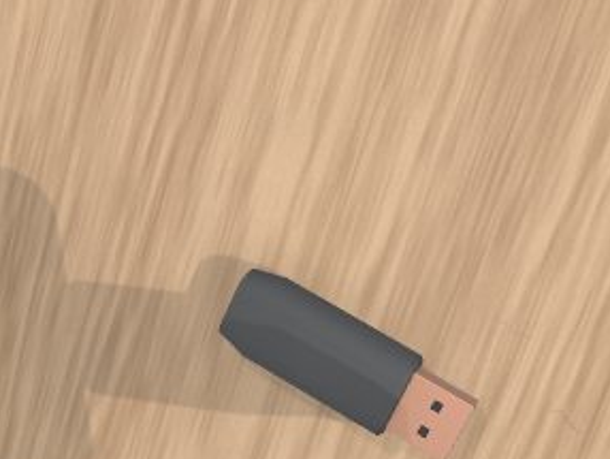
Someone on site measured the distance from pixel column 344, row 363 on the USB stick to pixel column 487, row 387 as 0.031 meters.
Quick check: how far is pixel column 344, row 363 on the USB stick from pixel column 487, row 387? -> 0.031 meters.
